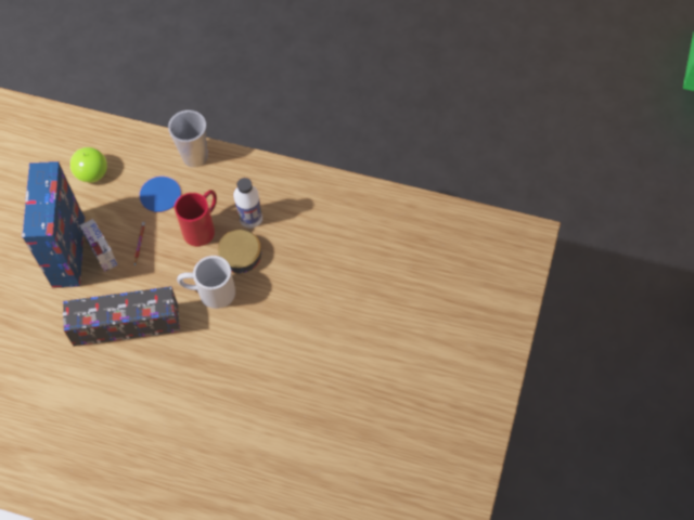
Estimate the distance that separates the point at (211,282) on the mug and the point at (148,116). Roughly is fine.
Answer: Straight line: 1.1 meters.
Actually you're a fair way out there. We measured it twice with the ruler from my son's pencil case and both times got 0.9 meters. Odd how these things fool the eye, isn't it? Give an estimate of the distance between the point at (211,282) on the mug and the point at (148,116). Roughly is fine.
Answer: Based on your figure, 0.9 meters.
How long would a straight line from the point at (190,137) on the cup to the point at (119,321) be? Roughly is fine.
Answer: 0.4 meters
